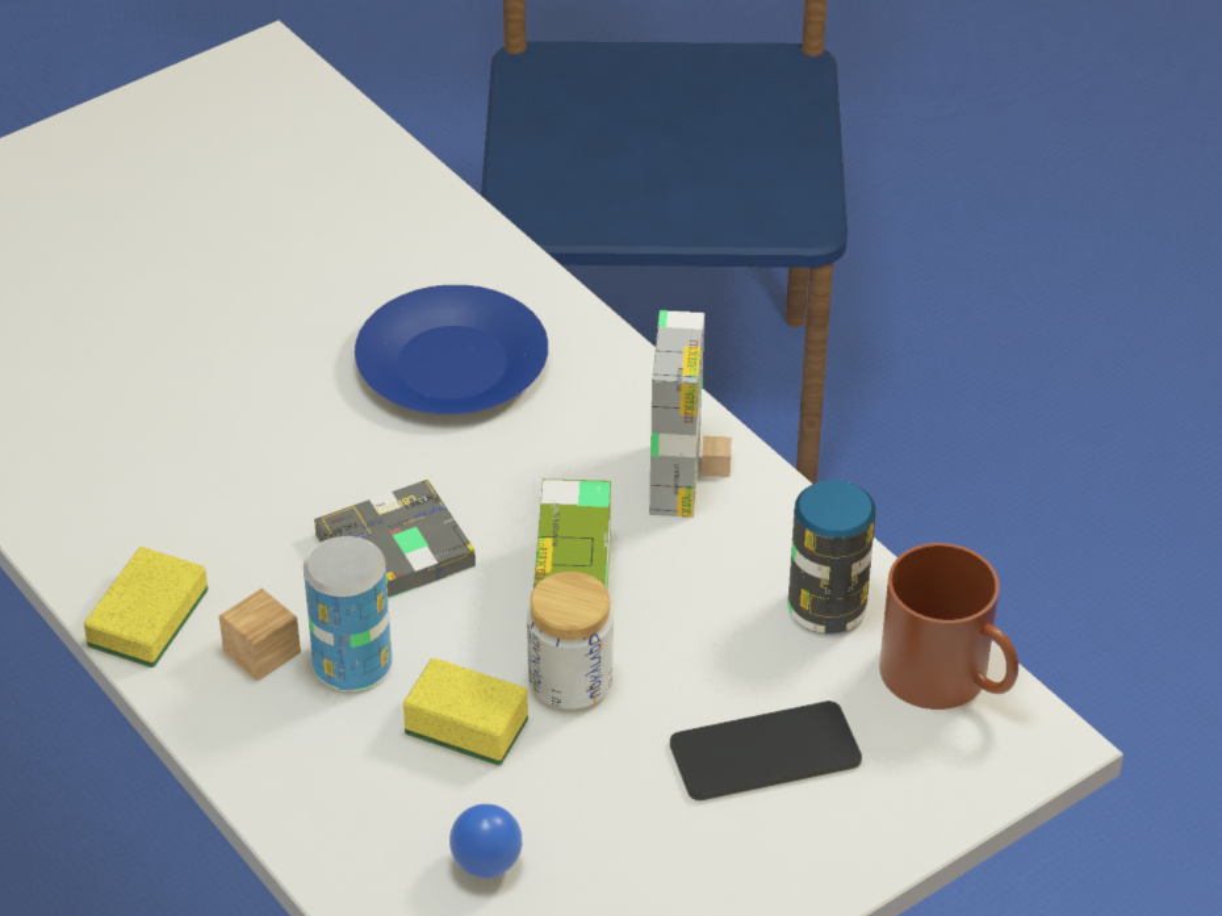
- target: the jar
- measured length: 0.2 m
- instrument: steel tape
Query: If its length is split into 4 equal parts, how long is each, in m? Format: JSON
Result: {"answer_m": 0.05}
